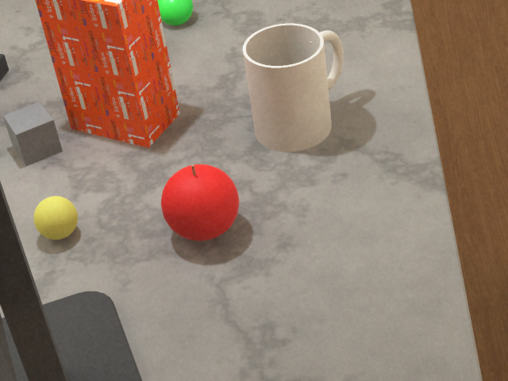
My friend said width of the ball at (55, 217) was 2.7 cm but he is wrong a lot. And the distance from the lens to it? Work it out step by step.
Physical span ≈ 3.8 cm
Endpoints: (34, 217), (77, 217)
Apparent span = 77 - 34 = 43 px
Focal length ≈ 1120 px
Distance = focal length * physical span / apparent span = 1120 * 3.8 / 43 = 99.0 cm
